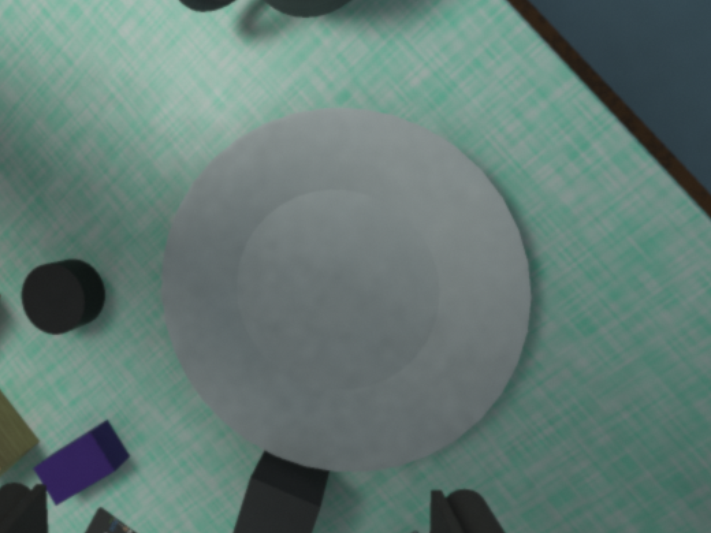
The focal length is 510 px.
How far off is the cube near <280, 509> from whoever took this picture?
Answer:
31.1 centimetres
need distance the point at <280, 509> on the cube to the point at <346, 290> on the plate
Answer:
13.8 centimetres
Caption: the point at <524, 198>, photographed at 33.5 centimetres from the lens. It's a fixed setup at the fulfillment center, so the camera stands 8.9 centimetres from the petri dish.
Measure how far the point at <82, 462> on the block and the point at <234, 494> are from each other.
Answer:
11.5 centimetres
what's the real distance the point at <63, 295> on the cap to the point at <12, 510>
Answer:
30.2 centimetres
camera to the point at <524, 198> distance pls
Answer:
33.5 centimetres
